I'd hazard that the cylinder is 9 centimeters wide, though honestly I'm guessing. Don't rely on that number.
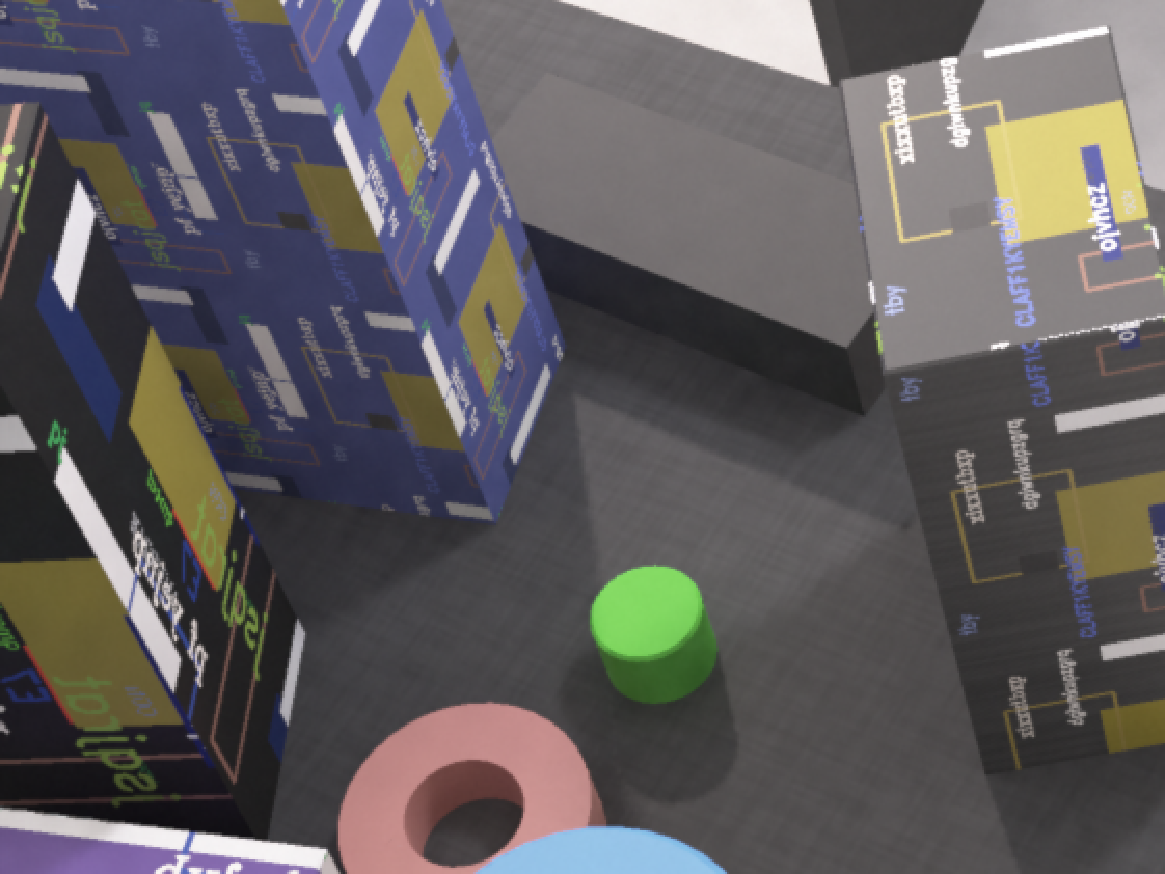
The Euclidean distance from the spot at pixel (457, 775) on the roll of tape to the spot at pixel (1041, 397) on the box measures 22 centimeters.
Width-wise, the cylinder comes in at 3 centimeters.
